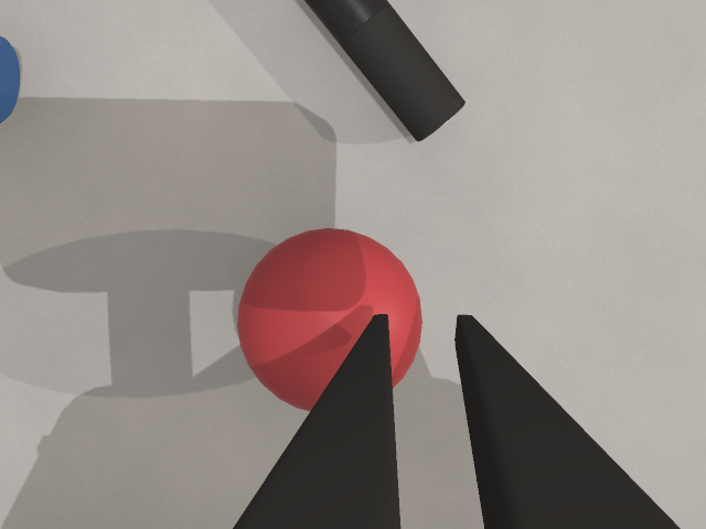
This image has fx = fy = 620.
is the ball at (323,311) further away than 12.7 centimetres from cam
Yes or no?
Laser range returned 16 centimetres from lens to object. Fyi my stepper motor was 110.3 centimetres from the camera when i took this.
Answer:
yes
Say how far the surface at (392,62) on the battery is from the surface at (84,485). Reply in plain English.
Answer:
17.4 centimetres
